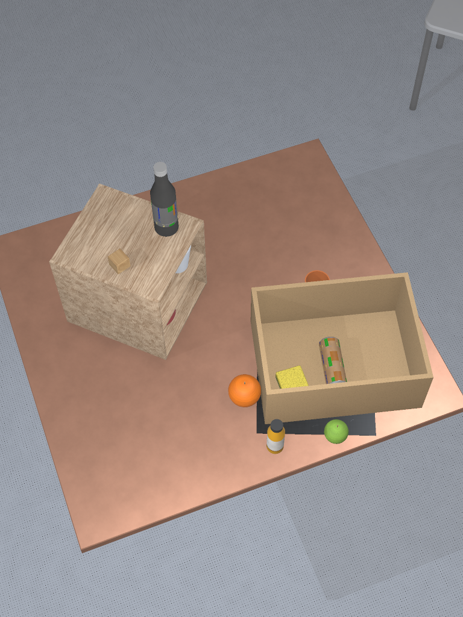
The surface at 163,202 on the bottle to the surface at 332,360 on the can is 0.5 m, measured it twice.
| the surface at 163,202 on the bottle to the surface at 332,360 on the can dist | 0.5 m. |
